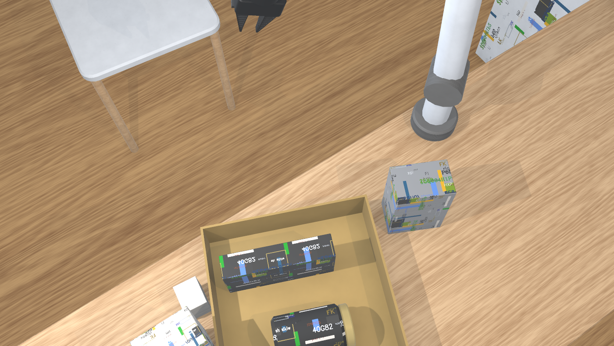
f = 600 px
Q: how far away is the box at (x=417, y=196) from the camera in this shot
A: 98.2 centimetres.
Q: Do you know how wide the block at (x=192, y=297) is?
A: 4.4 centimetres.
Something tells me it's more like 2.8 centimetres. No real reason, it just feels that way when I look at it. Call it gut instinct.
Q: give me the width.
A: 4.4 centimetres.
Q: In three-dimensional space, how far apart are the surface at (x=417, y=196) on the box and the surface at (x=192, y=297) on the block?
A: 41.2 centimetres.
